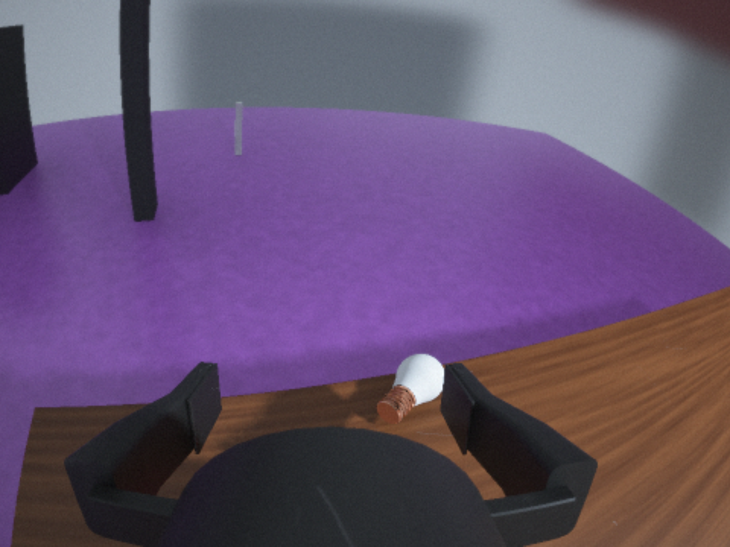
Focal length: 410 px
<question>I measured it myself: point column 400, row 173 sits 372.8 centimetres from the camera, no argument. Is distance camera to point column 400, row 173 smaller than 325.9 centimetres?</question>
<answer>No.</answer>
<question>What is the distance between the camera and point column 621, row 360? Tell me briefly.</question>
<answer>34.5 centimetres.</answer>
